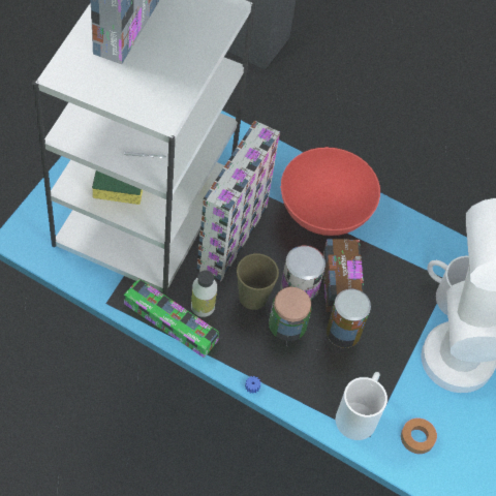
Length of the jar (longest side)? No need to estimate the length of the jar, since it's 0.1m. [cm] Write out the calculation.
Physical span ≈ 10.0 cm (from the question)
So the length is 10.0 cm.
